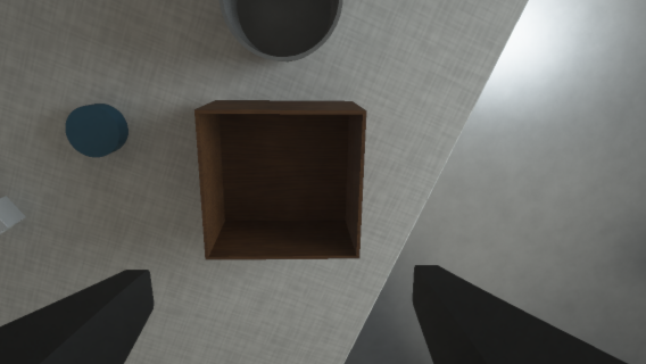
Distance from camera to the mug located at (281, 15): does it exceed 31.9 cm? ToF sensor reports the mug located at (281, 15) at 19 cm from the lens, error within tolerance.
no
